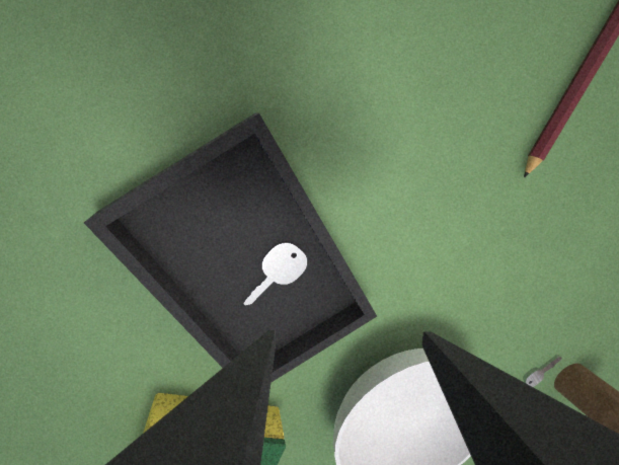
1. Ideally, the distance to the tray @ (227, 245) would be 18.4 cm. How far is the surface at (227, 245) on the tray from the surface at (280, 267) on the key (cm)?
3.6 cm
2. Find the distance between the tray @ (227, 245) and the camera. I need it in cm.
20.3 cm
